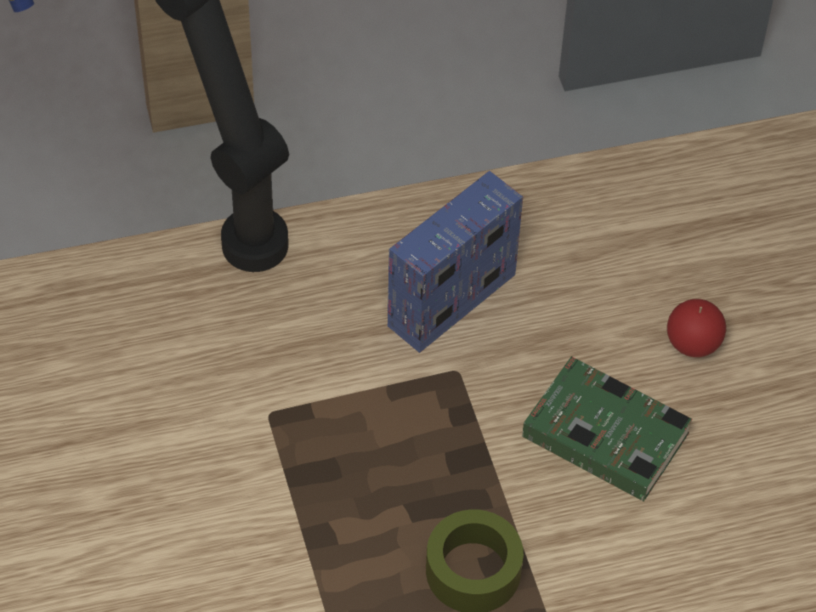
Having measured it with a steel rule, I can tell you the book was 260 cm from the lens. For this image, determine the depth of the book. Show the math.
Depth ≈ 260.0 cm (as stated)
Answer: 260.0 cm
